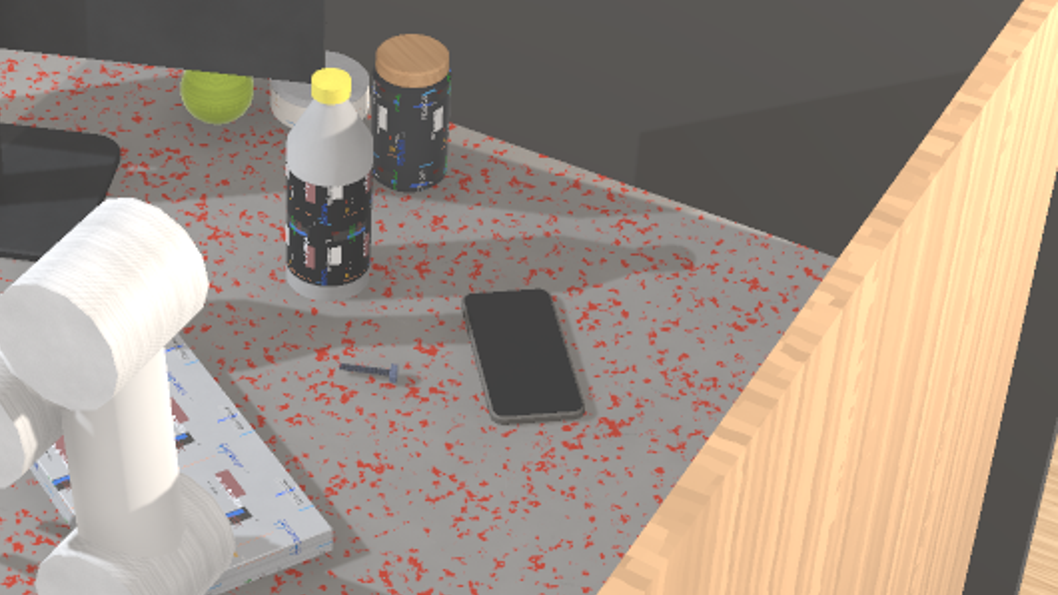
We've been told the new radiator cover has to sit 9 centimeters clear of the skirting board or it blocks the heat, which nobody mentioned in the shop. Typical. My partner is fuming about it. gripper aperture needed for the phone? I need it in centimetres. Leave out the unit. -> 7
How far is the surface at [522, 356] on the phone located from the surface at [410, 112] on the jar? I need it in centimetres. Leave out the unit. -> 24
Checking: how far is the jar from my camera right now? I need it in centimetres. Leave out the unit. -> 218
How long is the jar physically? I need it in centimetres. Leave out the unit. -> 13
